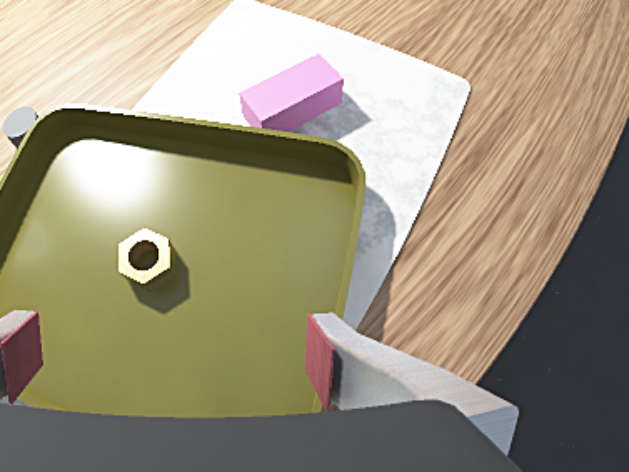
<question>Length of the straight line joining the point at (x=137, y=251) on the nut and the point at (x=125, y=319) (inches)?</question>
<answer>~2.1 in</answer>
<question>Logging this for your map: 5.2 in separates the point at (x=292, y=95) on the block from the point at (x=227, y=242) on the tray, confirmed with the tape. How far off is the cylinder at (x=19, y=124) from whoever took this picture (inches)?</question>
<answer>~14.6 in</answer>
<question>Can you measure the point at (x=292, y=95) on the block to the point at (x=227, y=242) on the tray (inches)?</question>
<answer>5.2 in</answer>
